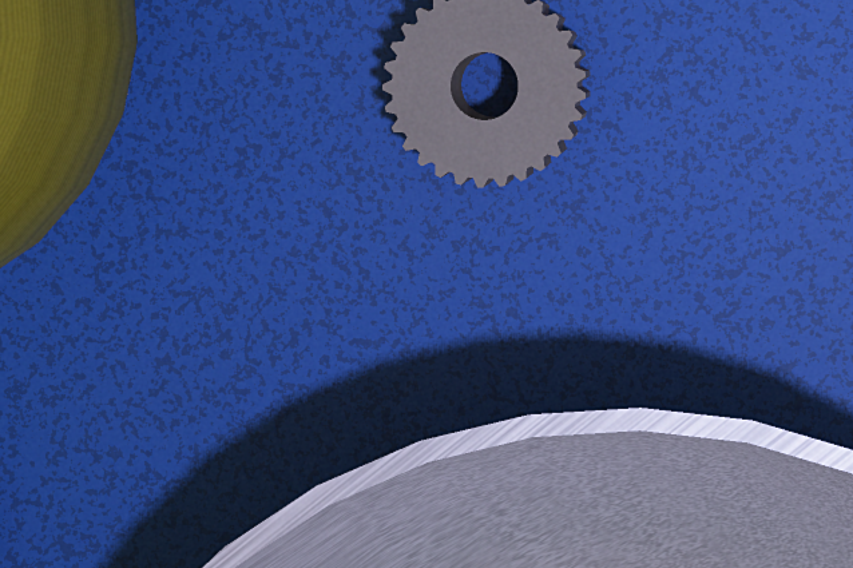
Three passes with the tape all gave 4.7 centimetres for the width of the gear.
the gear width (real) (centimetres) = 4.7
